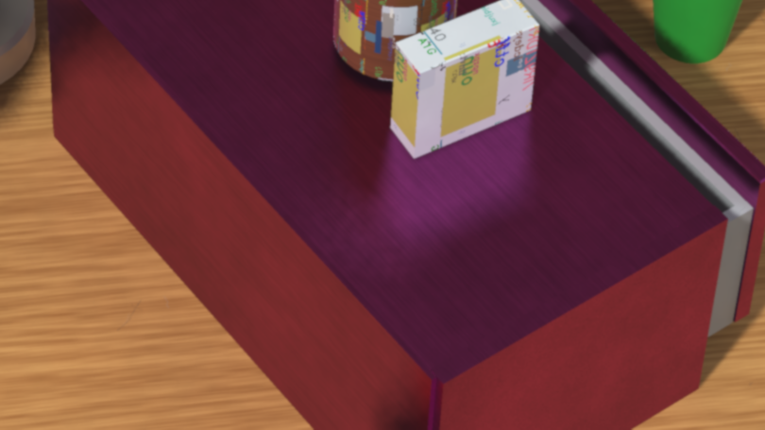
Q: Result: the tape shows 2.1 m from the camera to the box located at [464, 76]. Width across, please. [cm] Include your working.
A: Depth ≈ 210.0 cm (given)
Edge pixels: (392, 105), (537, 45)
Size in pixels = √((537 − 392)² + (105 − 45)²) = 157 px
Focal length ≈ 3530 px
True size = depth × size in pixels ÷ focal length = 210.0 × 157 ÷ 3530 = 9.3 cm
